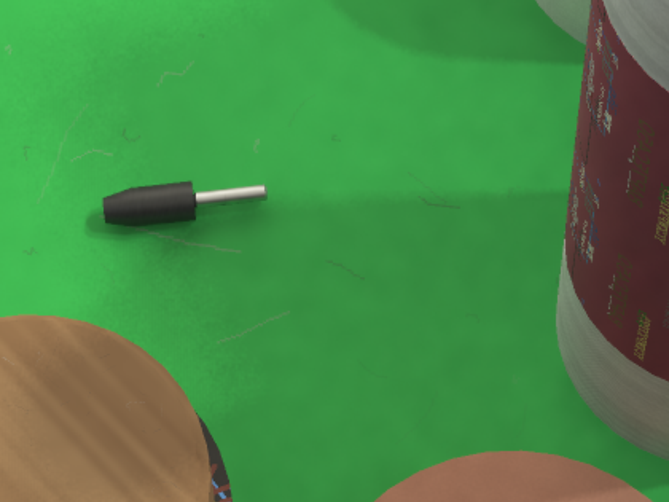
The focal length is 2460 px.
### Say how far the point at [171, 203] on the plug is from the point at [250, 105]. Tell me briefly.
Somewhere around 39 mm.

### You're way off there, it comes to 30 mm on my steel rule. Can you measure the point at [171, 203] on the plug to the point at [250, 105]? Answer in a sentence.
You said it's 30 mm.

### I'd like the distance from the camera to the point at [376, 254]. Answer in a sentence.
The camera is 466 mm from the point at [376, 254].

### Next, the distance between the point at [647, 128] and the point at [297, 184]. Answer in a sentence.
I get 127 mm.

